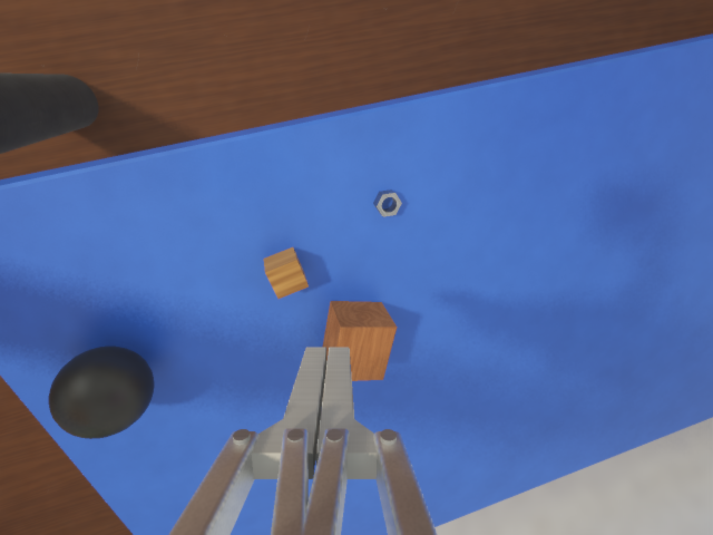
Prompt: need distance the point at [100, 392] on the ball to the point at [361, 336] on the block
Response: 16.1 cm

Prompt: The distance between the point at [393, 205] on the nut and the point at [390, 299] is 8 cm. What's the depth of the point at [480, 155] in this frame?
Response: 27.3 cm

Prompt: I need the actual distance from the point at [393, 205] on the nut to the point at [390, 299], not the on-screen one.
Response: 8 cm

